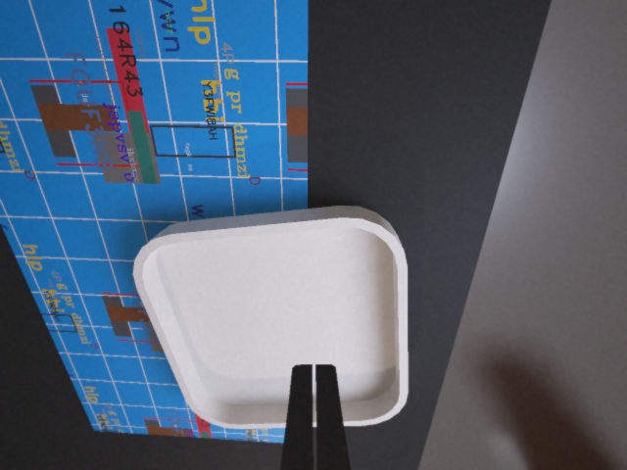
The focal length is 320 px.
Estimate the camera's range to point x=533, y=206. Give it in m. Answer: 1.072 m
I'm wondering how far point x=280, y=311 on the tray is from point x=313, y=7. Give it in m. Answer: 0.224 m
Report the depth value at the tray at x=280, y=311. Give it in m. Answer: 0.28 m
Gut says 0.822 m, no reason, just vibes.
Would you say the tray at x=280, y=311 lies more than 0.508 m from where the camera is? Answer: no
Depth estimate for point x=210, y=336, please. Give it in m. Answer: 0.297 m
